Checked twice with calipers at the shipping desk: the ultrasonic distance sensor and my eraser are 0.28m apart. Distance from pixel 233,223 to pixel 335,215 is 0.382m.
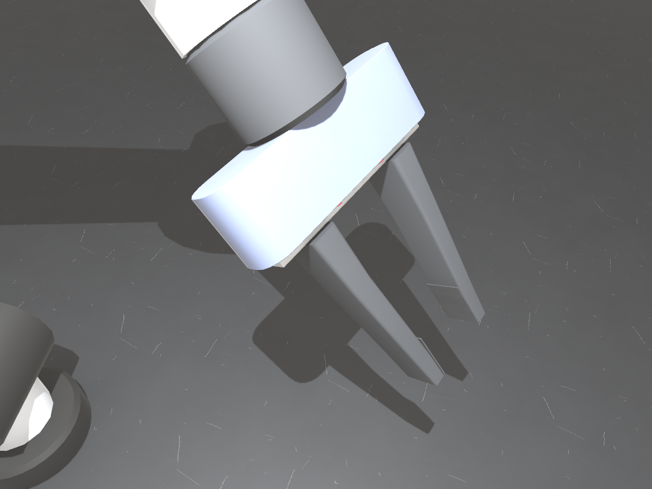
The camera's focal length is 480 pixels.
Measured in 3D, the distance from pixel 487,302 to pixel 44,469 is 0.393m.
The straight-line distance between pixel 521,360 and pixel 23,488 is 0.401m.
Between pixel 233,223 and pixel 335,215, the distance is 0.382m.
